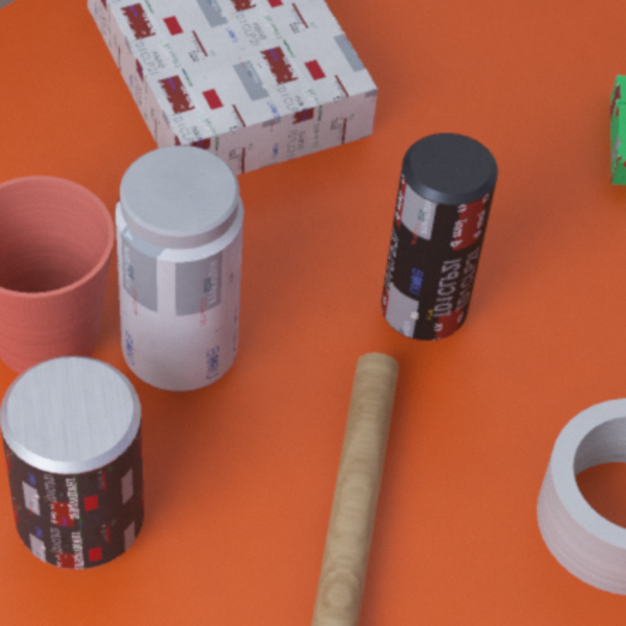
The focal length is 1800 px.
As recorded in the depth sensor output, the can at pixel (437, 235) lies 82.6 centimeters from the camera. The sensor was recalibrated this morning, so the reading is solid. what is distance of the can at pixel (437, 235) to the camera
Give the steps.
Depth = 82.6 cm (as stated)
No estimate is needed, so the answer is 82.6 cm.
